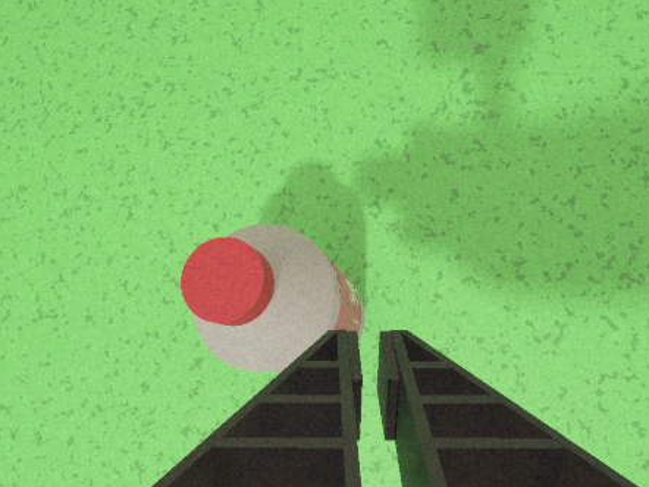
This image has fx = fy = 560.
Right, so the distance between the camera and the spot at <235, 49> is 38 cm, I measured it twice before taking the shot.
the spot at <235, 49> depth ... 38 cm.
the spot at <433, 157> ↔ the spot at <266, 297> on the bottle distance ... 18.1 cm.
